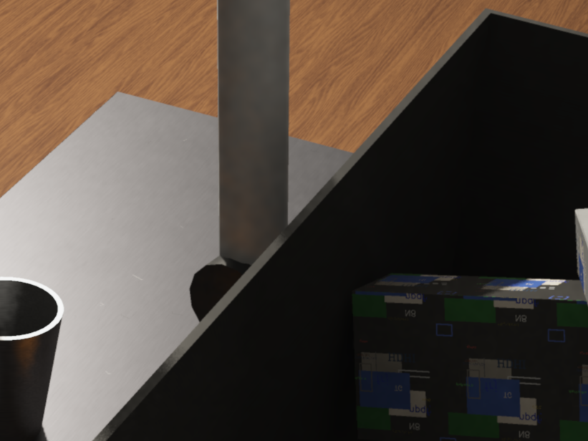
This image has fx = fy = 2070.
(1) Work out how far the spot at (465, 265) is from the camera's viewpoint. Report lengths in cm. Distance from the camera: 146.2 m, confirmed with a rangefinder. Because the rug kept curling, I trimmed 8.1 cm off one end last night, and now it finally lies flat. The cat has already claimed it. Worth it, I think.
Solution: It looks closer to 146.2 cm, so I'd double-check that 146.2 m.
